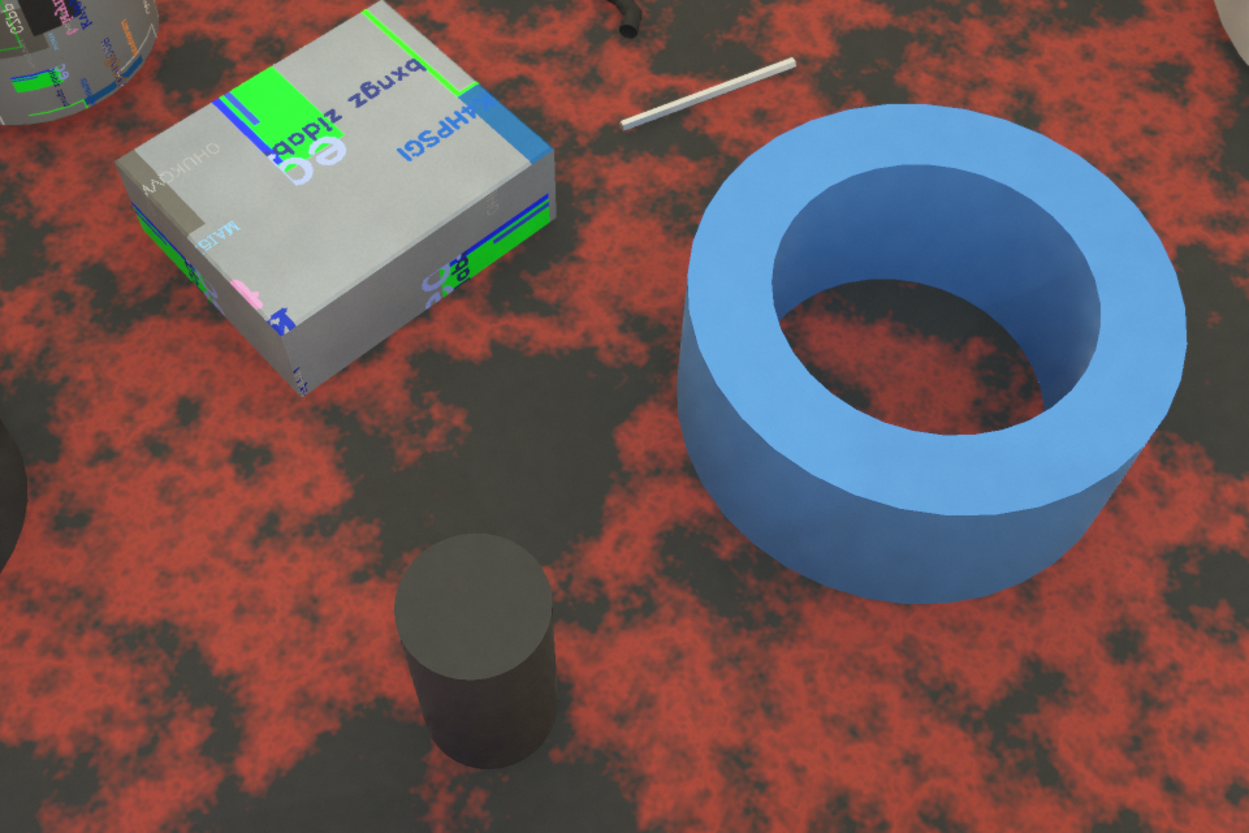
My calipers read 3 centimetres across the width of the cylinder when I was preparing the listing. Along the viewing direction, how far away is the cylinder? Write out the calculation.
True size ≈ 3.0 cm (given)
Edge pixels: (404, 655), (555, 647)
Apparent size = √((555 - 404)² + (655 - 647)²) = 151 px
Focal length ≈ 1460 px
Distance = focal length · true size / apparent size = 1460 · 3.0 / 151 = 29.0 cm
